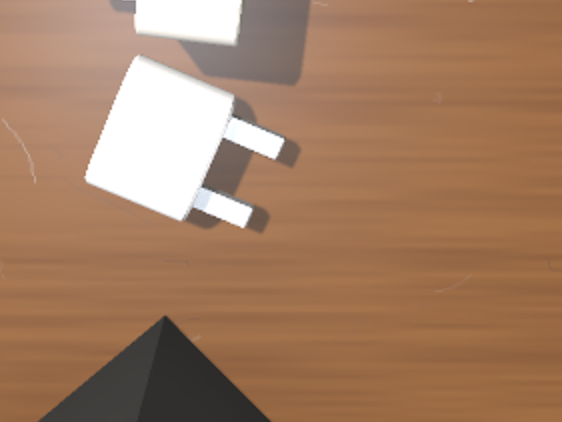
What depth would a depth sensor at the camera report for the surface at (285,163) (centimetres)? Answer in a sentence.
It's roughly 33.3 cm from the lens.
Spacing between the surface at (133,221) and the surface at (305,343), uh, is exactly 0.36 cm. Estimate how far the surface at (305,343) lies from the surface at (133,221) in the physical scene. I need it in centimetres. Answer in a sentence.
About 6.4 cm, going by the photo. Is 0.36 cm a typo?
